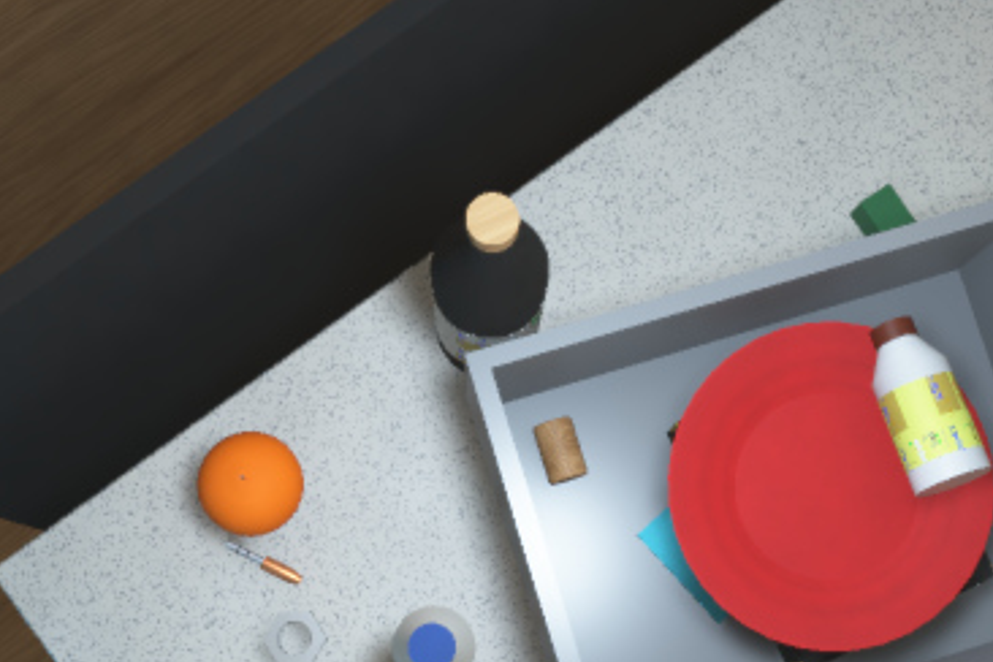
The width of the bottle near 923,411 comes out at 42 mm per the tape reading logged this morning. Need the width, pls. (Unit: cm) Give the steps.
True size ≈ 4.2 cm (your figure)
So the width is 4.2 cm.
